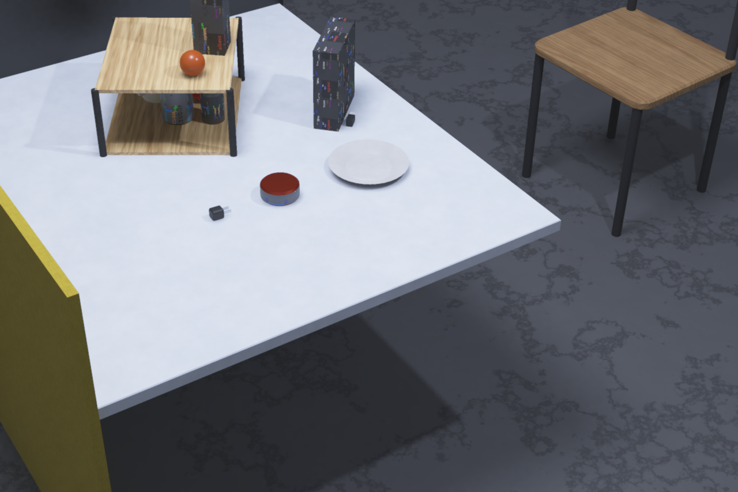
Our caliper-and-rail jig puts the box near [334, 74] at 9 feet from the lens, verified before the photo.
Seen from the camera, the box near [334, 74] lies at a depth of 9 feet.
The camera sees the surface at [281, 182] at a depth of 9 feet.
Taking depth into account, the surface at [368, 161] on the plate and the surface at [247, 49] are 2 feet apart.
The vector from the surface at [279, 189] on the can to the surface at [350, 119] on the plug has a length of 1 foot.
